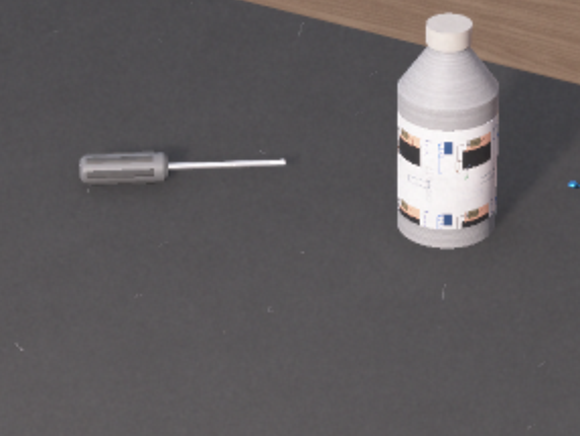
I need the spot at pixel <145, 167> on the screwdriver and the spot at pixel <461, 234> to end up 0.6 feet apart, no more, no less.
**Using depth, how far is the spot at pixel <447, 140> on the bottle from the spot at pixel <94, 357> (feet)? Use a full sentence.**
The straight-line distance between the spot at pixel <447, 140> on the bottle and the spot at pixel <94, 357> is 0.9 feet.

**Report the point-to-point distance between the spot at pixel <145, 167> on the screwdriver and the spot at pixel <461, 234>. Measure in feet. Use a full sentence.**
The direct distance between the spot at pixel <145, 167> on the screwdriver and the spot at pixel <461, 234> works out to 0.8 feet.

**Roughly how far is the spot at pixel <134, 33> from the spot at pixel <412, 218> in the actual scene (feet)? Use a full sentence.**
Measured point to point, the spot at pixel <134, 33> and the spot at pixel <412, 218> are 1.3 feet apart.

